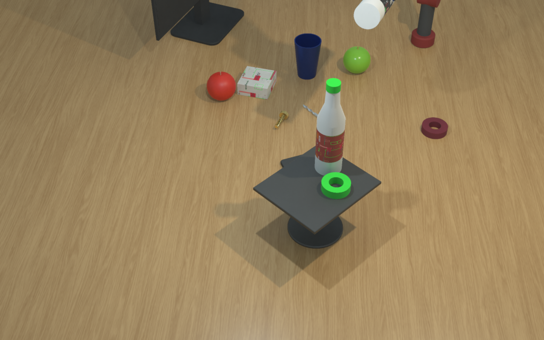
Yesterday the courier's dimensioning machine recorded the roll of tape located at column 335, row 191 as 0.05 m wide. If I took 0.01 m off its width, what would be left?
0.04 m.
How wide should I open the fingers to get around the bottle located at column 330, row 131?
About 0.05 m.
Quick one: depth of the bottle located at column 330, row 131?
About 1.23 m.
